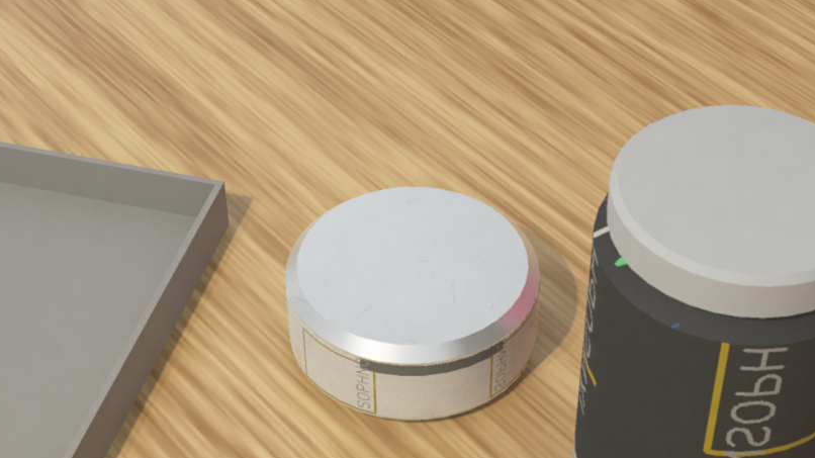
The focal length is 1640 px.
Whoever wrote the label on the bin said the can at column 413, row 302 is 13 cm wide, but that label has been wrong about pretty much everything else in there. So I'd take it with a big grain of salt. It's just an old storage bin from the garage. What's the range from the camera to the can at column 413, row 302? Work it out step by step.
Real size ~ 8.2 cm
Opposite edges: (287, 303), (537, 303)
Apparent size = 537 - 287 = 250 px
Depth = focal length * real size / apparent size = 1640 * 8.2 / 250 = 53.8 cm
